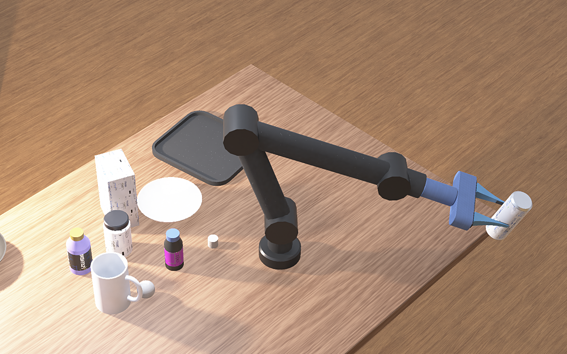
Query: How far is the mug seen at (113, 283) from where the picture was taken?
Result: 2.33 m.
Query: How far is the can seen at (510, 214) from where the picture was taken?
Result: Looks like 2.43 m.
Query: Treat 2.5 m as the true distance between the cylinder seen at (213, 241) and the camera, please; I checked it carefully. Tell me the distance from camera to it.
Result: The depth is 2.5 m.
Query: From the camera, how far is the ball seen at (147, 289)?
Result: The depth is 2.37 m.
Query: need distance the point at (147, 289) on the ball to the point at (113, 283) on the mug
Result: It comes to 0.1 m.
